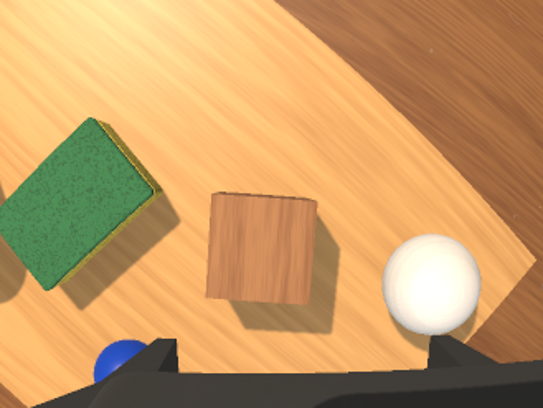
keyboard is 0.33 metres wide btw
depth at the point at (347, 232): 0.287 metres
